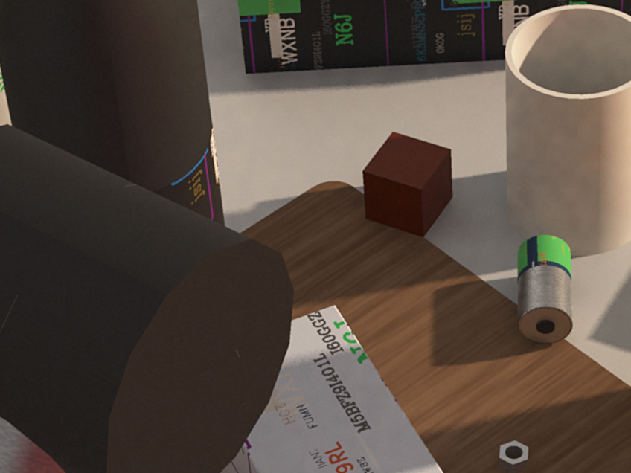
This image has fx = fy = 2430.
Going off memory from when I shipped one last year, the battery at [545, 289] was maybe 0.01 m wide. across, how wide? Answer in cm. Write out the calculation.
Depth ≈ 117.1 cm
Edges: (518, 289), (571, 289)
Span in the image = 571 - 518 = 53 px
Real span = depth · span in the image / focal length = 117.1 · 53 / 2430 = 2.6 cm
